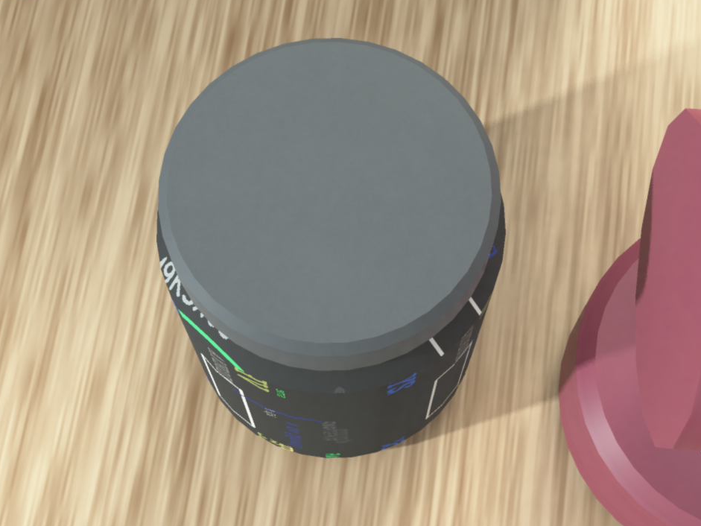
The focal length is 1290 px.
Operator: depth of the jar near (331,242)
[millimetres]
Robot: In camera coordinates, the jar near (331,242) has a depth of 247 mm.
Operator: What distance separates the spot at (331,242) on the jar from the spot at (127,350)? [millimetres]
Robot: A string stretched from the spot at (331,242) on the jar to the spot at (127,350) would measure 112 mm.
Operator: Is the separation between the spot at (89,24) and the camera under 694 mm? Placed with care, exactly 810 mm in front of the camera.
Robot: No
